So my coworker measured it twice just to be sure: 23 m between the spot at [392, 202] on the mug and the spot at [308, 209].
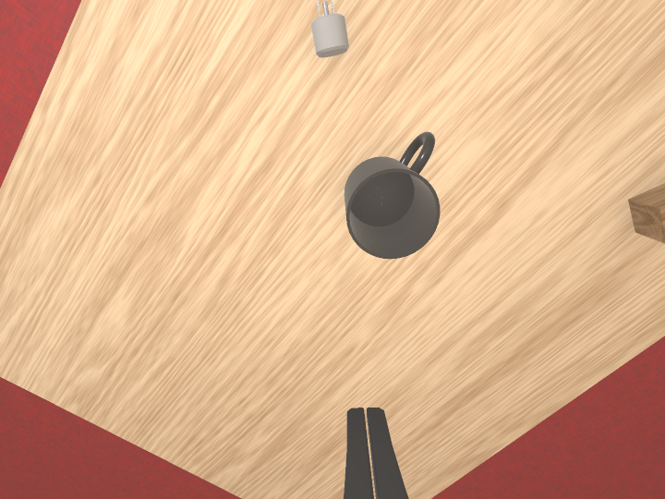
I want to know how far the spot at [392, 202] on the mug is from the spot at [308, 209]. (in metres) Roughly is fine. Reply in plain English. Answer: About 0.1 m, going by the photo. Is 23 m a typo?
